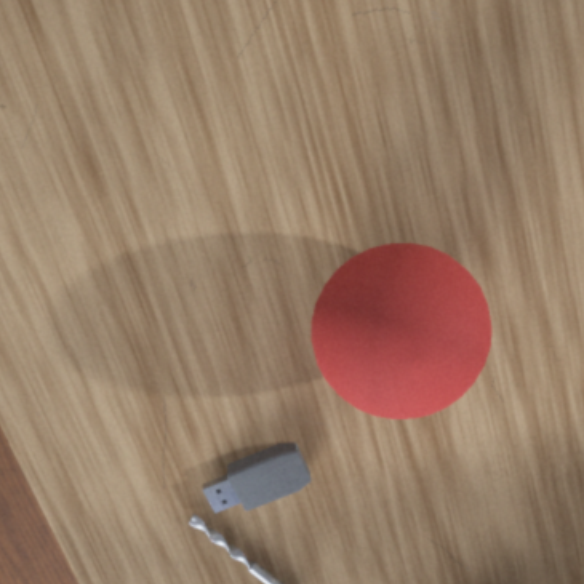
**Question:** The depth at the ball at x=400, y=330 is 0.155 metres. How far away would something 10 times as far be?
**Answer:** That comes to 1.55 metres.

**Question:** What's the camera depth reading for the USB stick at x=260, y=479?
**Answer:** The distance from the camera to the USB stick at x=260, y=479 is 0.202 metres.

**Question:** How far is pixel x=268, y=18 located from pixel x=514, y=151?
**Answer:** The Euclidean distance from pixel x=268, y=18 to pixel x=514, y=151 measures 0.07 metres.

